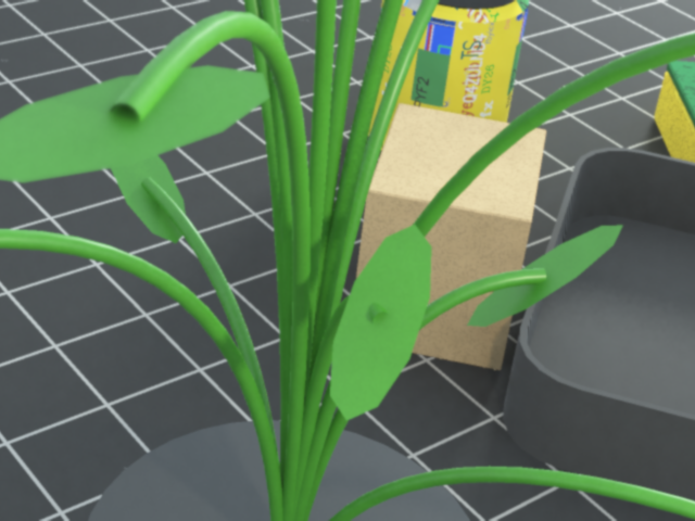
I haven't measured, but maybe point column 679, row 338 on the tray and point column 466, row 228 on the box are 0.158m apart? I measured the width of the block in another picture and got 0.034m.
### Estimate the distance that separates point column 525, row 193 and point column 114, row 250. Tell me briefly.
Roughly 0.349m in a straight line.

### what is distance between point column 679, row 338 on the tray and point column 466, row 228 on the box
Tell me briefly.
About 0.14m, straight-line.

